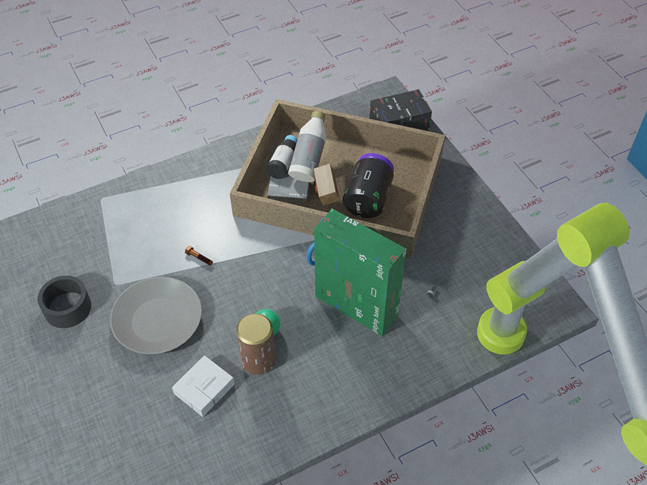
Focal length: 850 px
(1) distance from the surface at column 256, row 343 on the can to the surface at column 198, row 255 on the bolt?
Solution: Roughly 0.32 m.
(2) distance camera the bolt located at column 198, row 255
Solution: Roughly 1.77 m.
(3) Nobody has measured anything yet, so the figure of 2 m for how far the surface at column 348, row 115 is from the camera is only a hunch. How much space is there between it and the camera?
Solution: Roughly 1.93 m.
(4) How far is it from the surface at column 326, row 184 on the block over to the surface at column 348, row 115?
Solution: Roughly 0.22 m.
